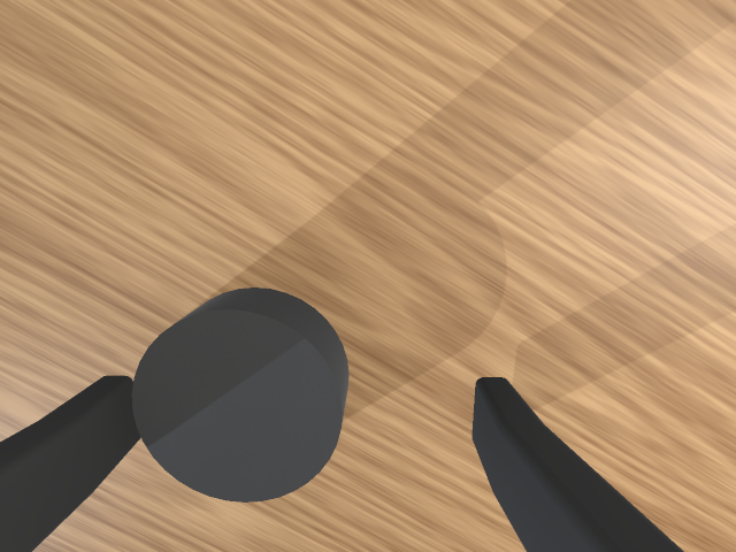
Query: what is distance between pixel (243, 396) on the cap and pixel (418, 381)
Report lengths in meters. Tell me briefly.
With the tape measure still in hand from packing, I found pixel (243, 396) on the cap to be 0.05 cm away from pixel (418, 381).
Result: I think there's been a mix-up: it looks like 0.05 m, not 0.05 cm.
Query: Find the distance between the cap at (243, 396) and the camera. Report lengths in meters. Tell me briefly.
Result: Looks like 0.105 m.
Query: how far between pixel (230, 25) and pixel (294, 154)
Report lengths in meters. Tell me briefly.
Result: Close to 0.035 m.
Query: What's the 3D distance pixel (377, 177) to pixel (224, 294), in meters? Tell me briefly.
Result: I'd say 0.053 m.
